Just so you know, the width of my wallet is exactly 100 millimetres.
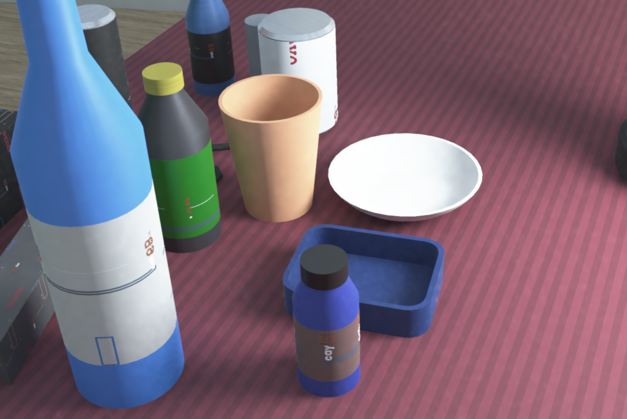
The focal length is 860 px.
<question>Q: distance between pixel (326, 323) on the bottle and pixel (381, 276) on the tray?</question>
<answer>About 142 millimetres</answer>
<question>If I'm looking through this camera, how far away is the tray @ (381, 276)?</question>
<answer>About 669 millimetres</answer>
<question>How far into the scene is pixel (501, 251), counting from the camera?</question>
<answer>About 694 millimetres</answer>
